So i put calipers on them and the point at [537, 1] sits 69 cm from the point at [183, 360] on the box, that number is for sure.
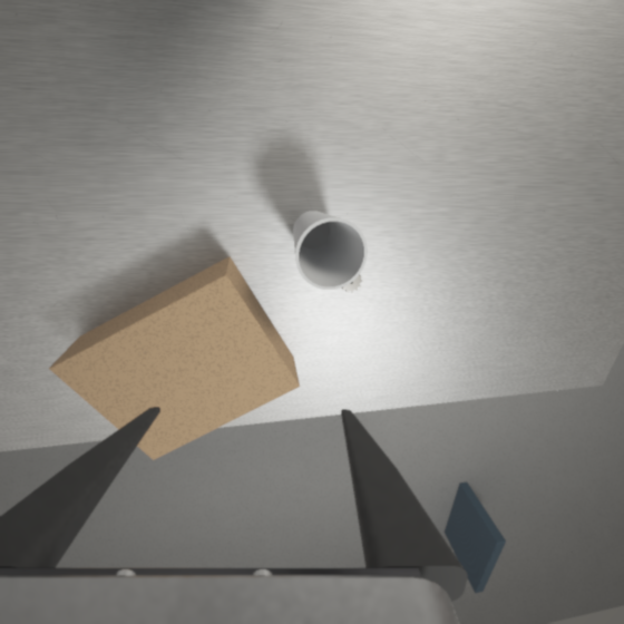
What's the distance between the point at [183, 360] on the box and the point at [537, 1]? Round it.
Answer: 69 cm
